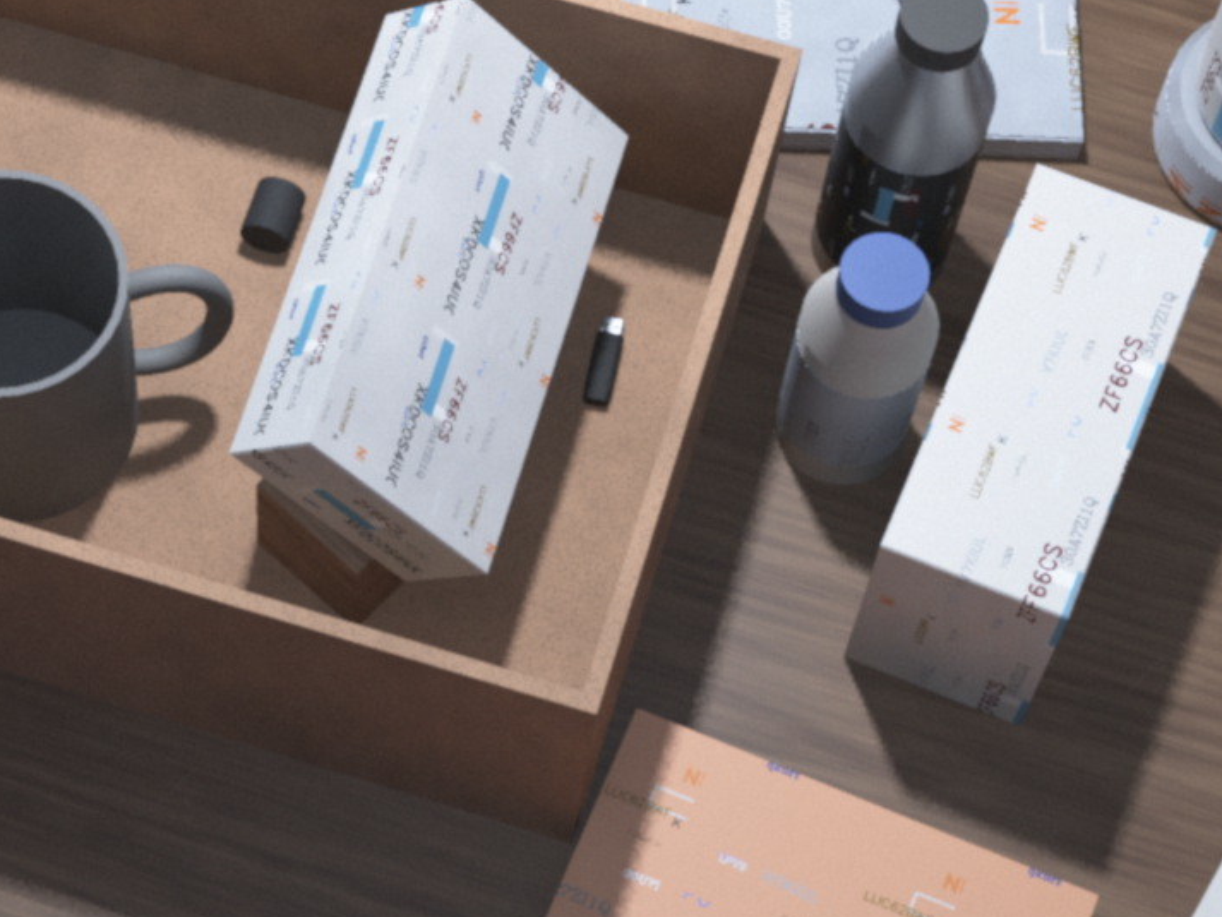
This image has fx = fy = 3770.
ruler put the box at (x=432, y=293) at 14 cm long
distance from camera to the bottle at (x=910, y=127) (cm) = 98
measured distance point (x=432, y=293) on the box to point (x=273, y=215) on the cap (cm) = 11
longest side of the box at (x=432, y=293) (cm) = 14
